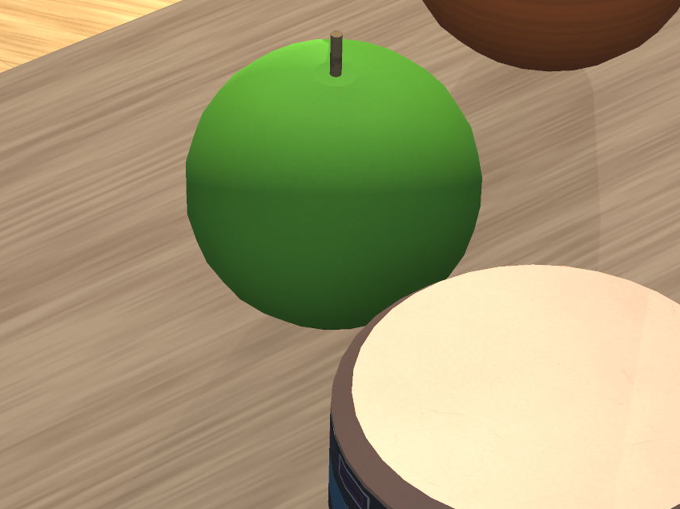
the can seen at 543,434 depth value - 56.6 cm.
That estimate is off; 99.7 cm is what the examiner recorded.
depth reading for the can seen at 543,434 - 99.7 cm.
